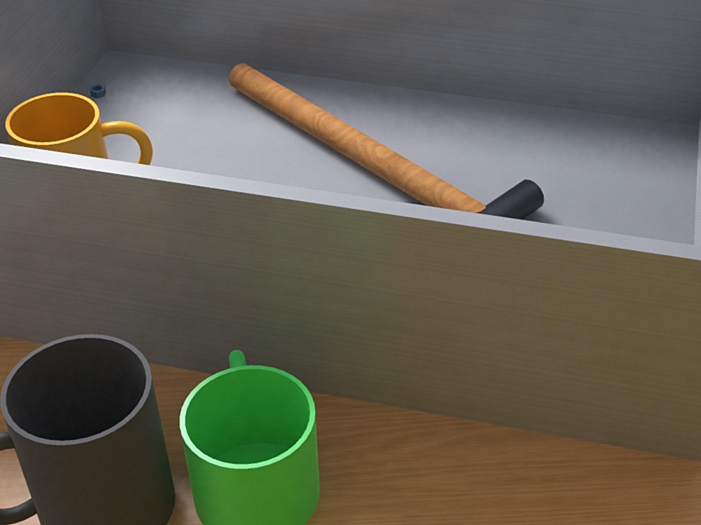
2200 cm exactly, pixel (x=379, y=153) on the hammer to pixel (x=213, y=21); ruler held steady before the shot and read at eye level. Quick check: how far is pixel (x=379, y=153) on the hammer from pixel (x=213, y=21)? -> About 24.1 cm, going by the photo. Is 2200 cm a typo?
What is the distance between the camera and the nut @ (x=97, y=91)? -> 105.3 cm
